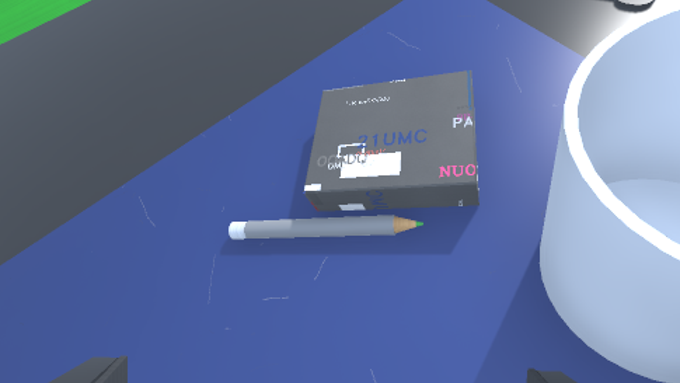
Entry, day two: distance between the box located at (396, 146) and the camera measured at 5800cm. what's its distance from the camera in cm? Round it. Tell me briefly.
About 21cm, going by the photo. Is 5800cm a typo?

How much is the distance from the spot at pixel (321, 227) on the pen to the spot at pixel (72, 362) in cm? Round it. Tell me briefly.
Around 16cm, point to point.

